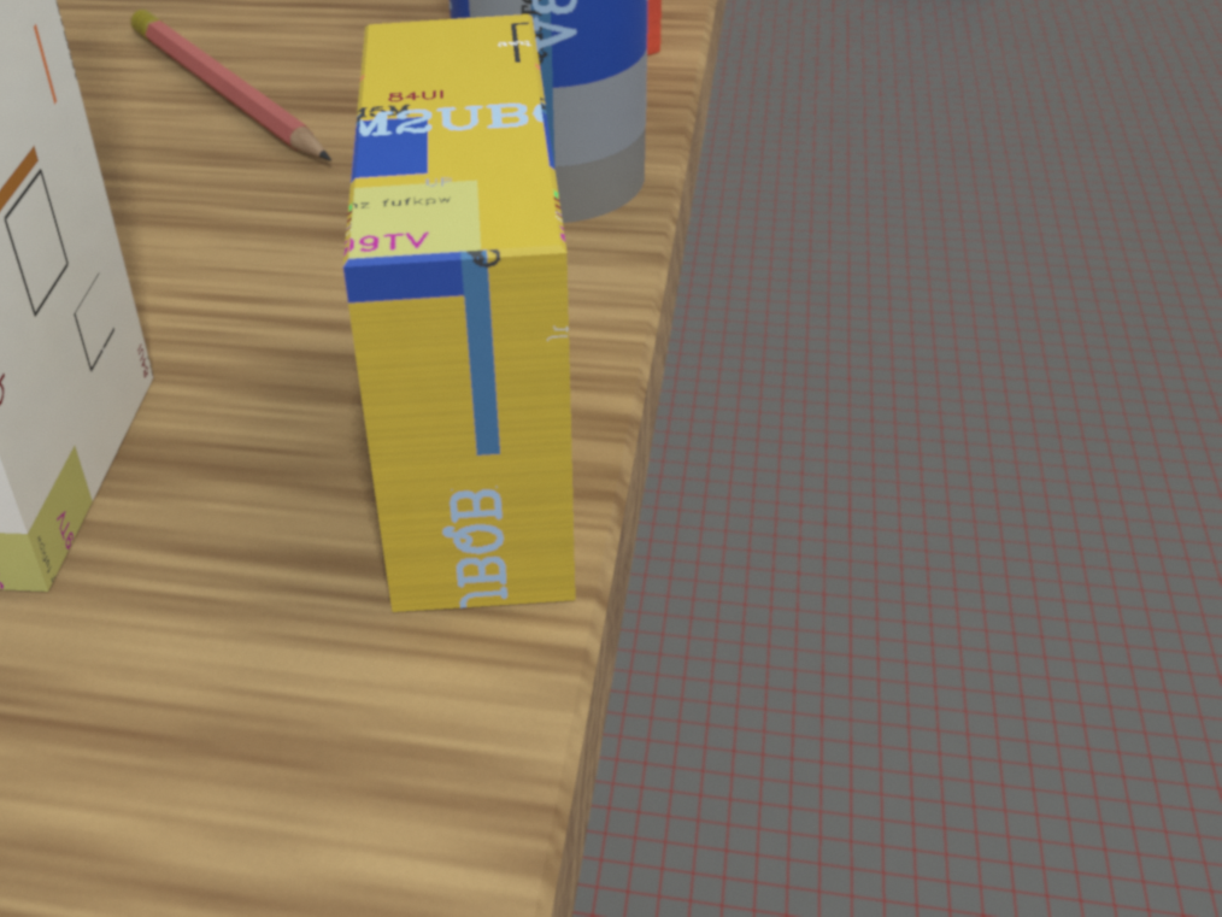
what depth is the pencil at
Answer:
about 375 millimetres
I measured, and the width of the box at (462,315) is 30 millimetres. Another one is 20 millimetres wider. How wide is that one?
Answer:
50 millimetres
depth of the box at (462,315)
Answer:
about 190 millimetres
